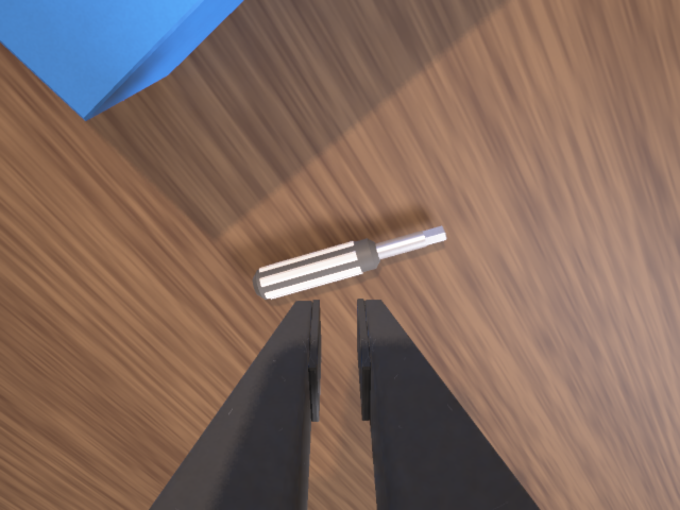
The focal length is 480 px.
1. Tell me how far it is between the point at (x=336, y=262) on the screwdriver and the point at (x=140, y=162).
100 millimeters
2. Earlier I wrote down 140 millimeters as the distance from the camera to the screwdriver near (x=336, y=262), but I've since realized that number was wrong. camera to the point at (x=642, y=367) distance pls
290 millimeters
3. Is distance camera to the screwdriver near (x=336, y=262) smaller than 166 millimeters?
No
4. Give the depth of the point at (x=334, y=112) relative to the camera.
211 millimeters
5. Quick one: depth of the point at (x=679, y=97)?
214 millimeters
